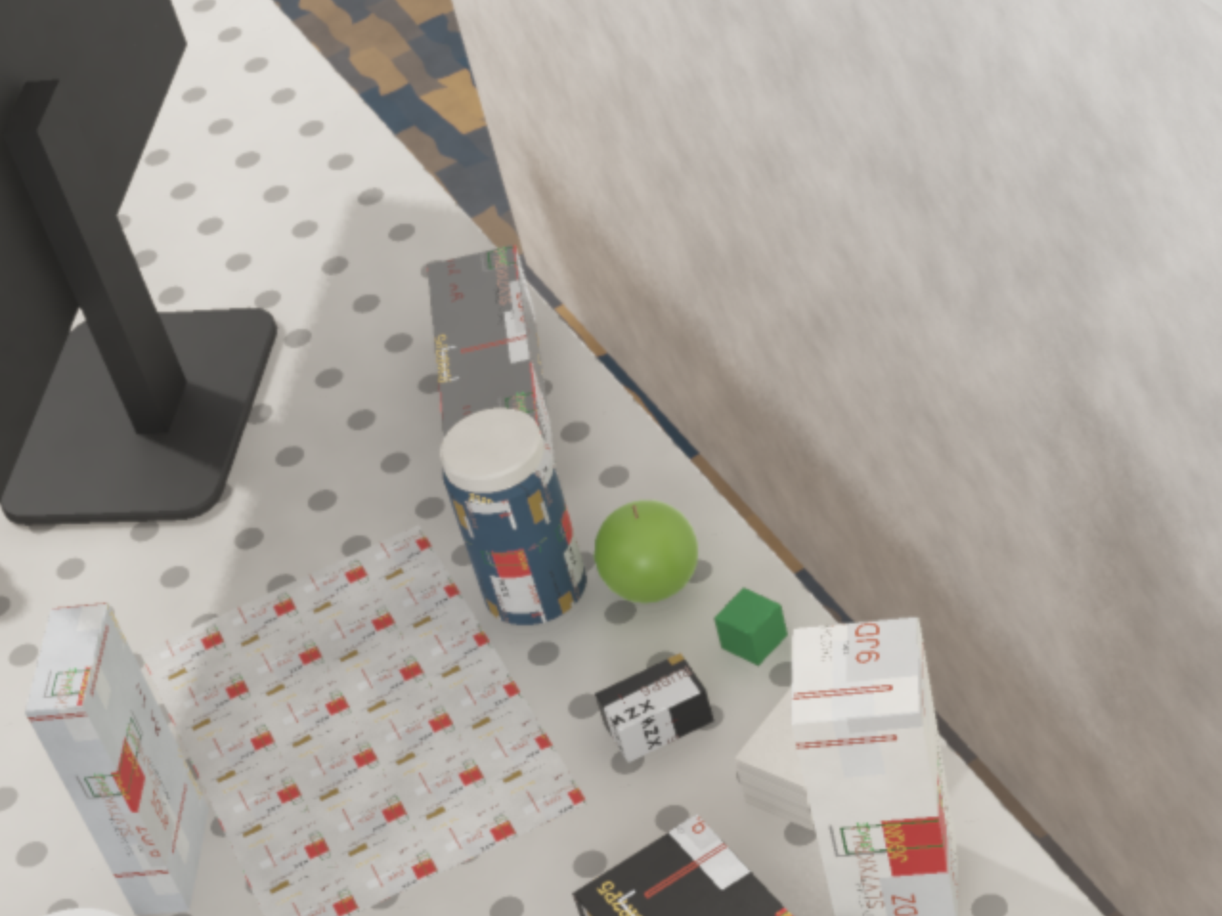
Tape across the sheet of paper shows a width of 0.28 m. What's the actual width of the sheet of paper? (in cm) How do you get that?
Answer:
Physical span = 28.0 cm (as stated)
There's nothing to calculate: the width is 28.0 cm.
